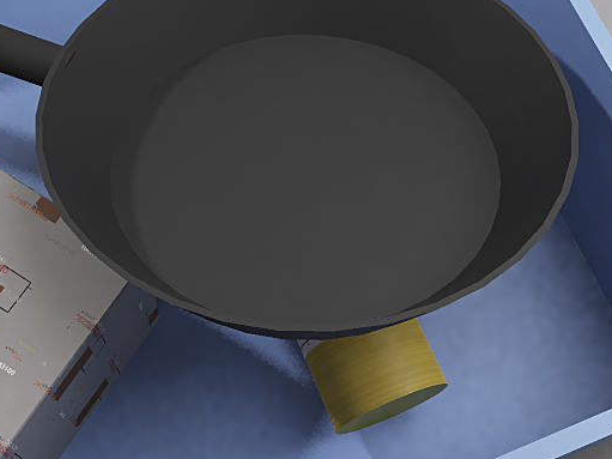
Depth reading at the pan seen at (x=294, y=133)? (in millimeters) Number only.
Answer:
490
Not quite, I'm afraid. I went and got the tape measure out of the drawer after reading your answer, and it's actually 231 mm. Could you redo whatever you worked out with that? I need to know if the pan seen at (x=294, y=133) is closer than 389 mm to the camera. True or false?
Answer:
True
